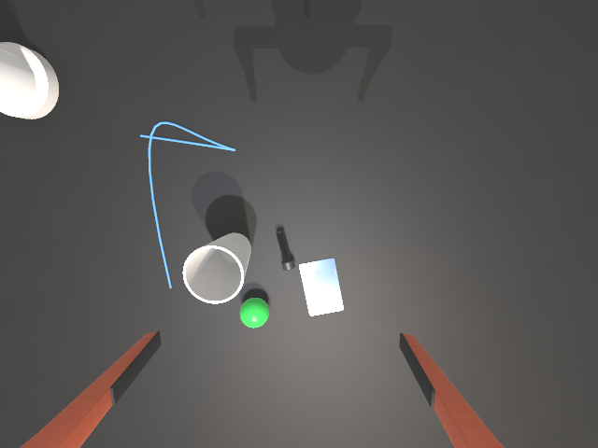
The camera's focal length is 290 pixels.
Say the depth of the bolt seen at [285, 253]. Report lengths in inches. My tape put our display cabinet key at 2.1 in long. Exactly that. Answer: 16.5
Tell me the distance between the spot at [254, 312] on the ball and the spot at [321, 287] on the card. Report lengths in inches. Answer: 4.2
